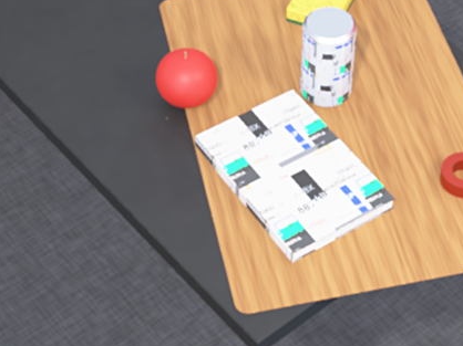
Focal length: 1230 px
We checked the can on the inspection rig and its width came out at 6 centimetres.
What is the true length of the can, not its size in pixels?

12 centimetres end to end.

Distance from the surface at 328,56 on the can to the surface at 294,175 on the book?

I get 14 centimetres.

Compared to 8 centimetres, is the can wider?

no

